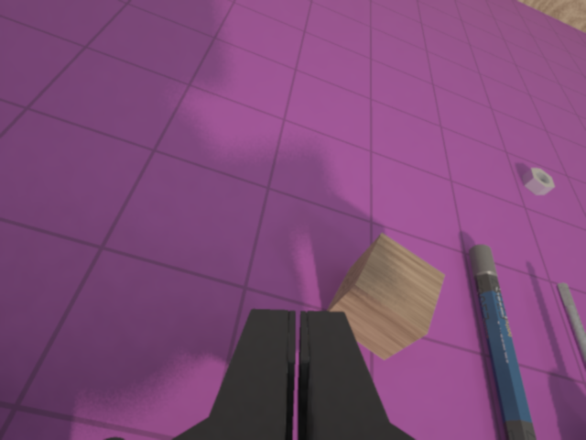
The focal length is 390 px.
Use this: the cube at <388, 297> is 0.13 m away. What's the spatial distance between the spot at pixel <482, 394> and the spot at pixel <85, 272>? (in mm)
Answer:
153 millimeters
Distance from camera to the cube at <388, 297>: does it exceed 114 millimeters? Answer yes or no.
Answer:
Yes
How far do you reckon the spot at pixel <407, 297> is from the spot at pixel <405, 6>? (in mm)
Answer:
341 millimeters
